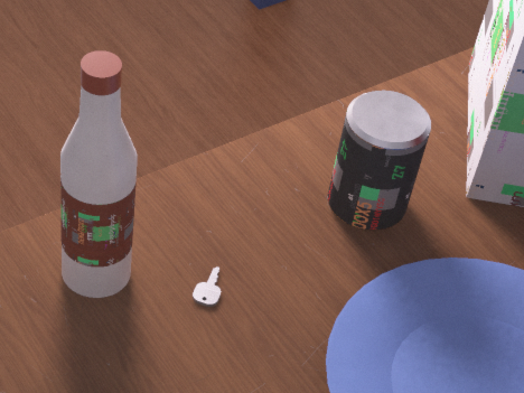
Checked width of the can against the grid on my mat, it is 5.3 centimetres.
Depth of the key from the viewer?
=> about 78.5 centimetres
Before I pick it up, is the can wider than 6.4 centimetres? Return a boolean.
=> false
